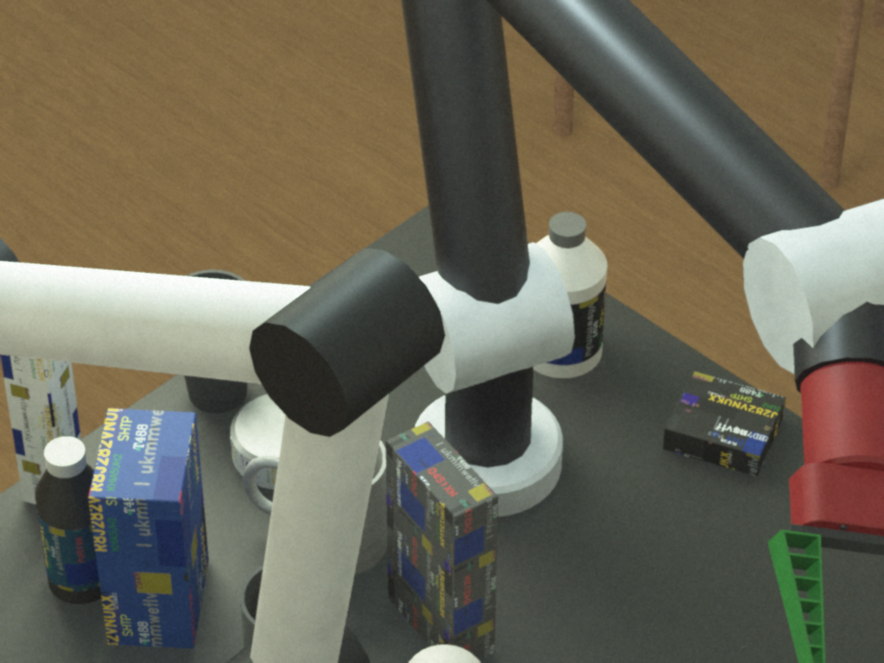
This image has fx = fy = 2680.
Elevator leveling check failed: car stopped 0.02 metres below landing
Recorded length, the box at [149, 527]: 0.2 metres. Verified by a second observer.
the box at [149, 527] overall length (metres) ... 0.2
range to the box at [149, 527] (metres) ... 2.1
